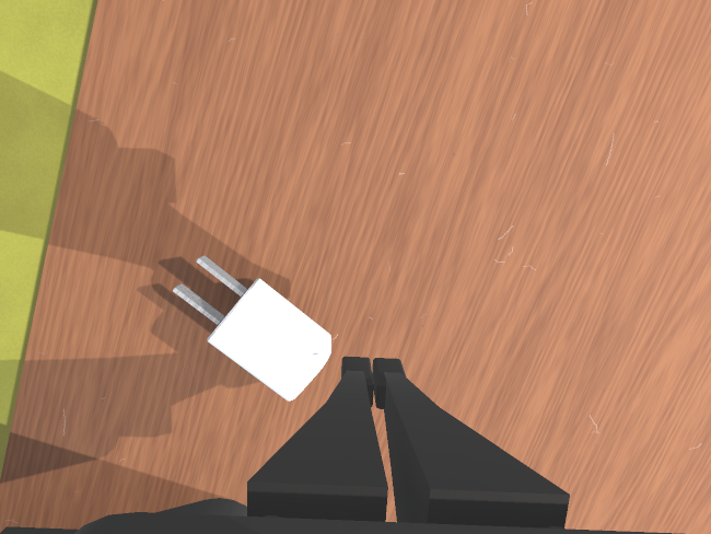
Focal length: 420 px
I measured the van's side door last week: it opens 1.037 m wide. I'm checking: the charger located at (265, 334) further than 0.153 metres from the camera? no
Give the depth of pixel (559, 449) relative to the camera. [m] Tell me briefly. Estimated at 0.174 metres.
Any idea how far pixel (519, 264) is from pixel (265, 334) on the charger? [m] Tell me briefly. Estimated: 0.097 metres.
